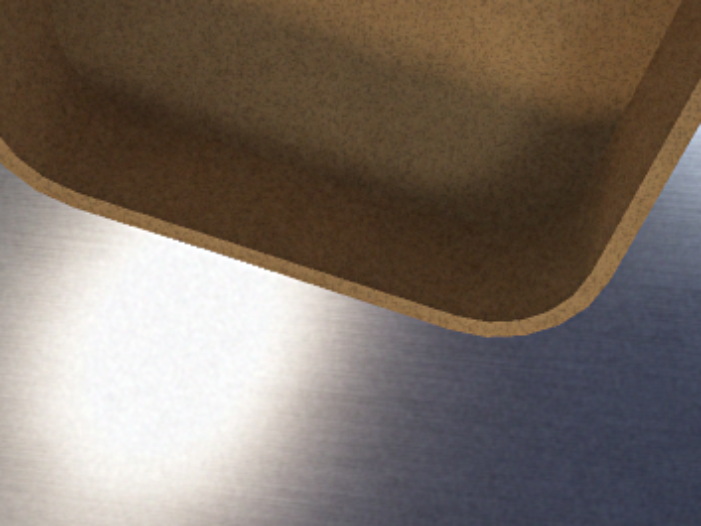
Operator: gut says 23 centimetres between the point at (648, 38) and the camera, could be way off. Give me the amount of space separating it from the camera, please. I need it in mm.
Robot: 257
